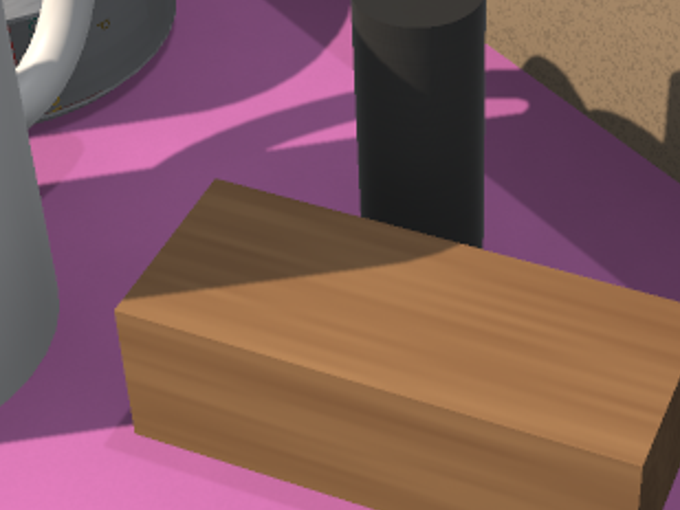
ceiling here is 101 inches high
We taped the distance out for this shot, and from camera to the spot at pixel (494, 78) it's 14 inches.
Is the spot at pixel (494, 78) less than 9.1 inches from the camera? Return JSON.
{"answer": false}
